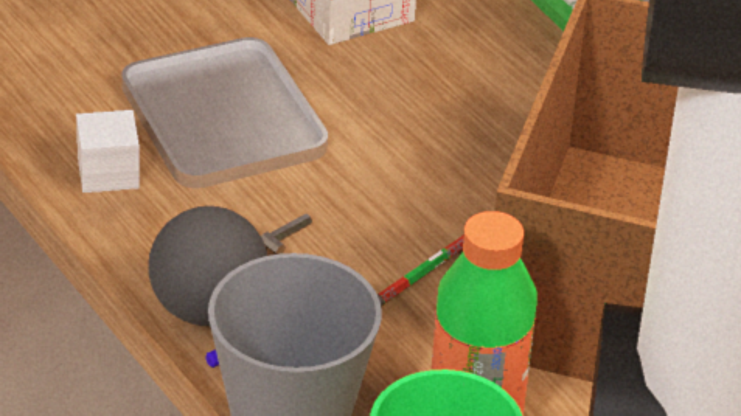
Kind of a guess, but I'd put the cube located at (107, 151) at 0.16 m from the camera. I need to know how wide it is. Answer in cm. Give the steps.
Distance ~ 145.3 cm
Opposite edges: (77, 153), (138, 149)
Apparent size = sqrt((138 - 77)**2 + (153 - 149)**2) = 61 px
Focal length ~ 2470 px
Real size = distance * apparent size / focal length = 145.3 * 61 / 2470 = 3.6 cm
